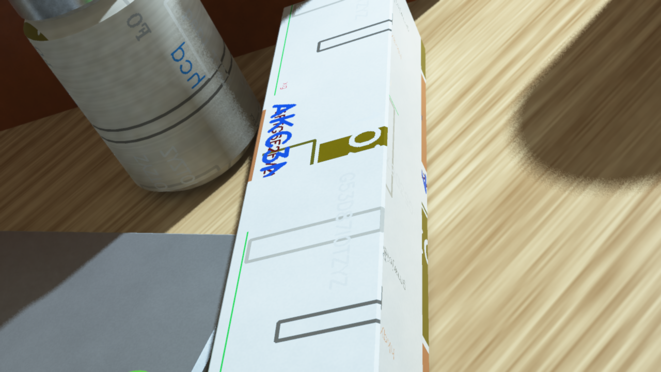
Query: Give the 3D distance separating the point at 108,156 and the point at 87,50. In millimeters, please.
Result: 102
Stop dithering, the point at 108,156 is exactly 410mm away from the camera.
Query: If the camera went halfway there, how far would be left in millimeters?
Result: 205
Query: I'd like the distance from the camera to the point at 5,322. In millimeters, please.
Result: 327
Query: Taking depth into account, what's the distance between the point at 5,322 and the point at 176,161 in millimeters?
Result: 87
